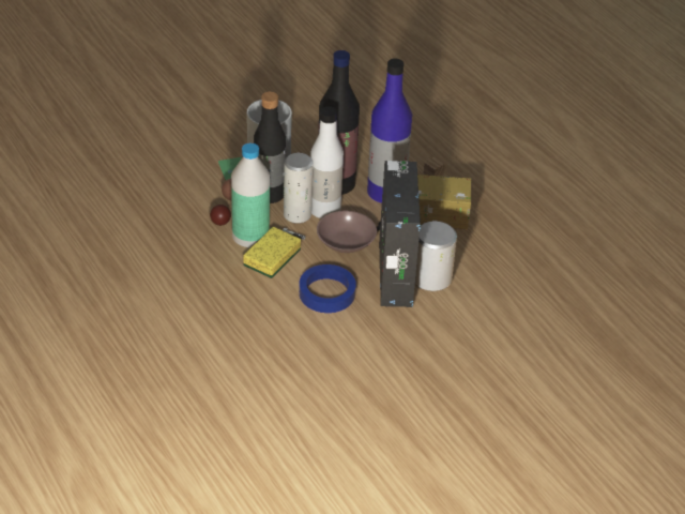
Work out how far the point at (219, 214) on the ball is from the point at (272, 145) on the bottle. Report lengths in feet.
approximately 0.5 feet

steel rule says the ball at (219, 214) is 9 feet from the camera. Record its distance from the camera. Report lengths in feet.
9 feet

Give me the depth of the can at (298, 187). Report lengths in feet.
approximately 8.9 feet

